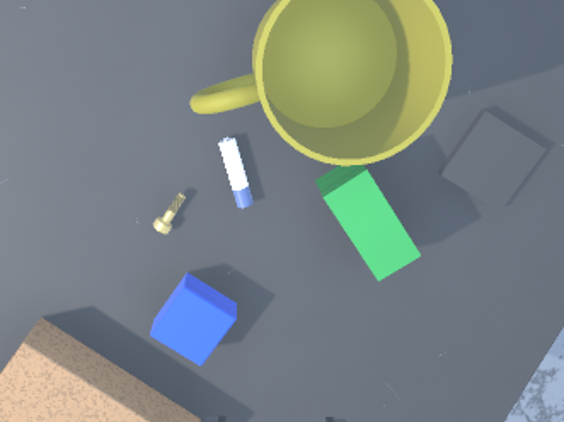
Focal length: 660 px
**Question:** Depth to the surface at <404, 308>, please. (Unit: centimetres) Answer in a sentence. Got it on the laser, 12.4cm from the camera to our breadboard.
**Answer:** The distance between the lens and the surface at <404, 308> is 45.9cm.

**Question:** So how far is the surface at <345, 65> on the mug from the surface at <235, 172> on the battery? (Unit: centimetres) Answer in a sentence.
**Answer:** From the surface at <345, 65> on the mug to the surface at <235, 172> on the battery it is 9.3cm.

